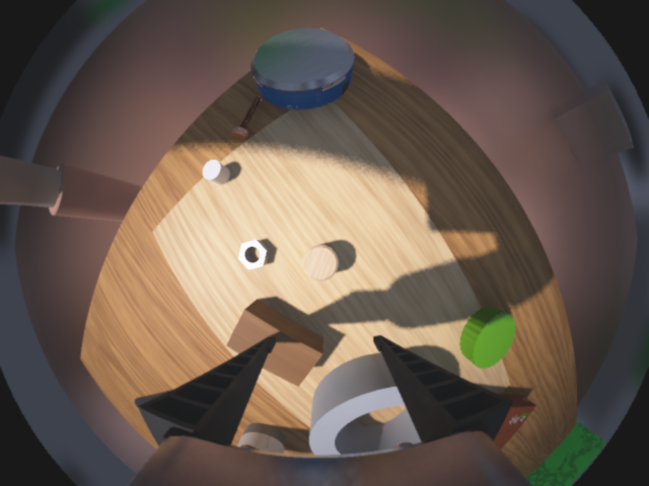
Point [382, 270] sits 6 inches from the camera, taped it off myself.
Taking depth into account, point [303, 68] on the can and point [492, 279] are 9 inches apart.
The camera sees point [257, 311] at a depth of 5 inches.
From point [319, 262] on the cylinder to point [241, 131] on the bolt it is 4 inches.
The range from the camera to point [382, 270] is 6 inches.
